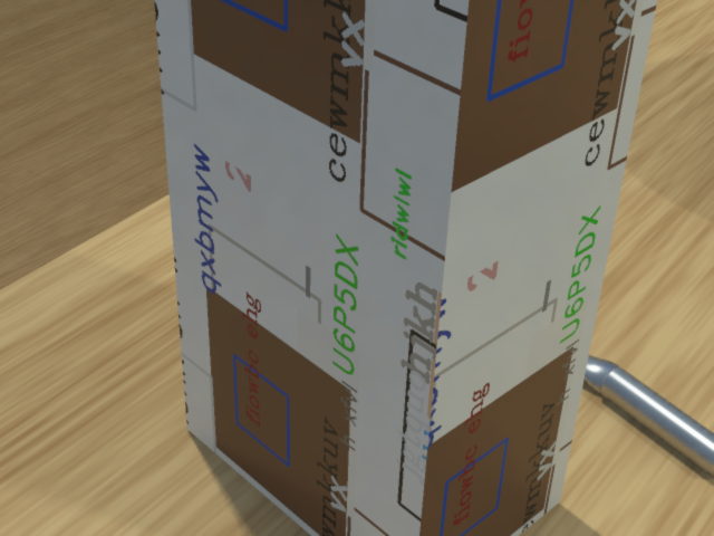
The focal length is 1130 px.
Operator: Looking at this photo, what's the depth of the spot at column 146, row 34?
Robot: Somewhere near 2452 mm.
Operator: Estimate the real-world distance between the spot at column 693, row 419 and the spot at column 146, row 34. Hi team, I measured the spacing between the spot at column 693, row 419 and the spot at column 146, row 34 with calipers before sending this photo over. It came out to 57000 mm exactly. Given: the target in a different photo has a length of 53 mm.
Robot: About 2250 mm, going by the photo. Is 57000 mm a typo?
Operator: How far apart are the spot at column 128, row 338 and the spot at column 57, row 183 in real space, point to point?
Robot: It comes to 1621 mm.
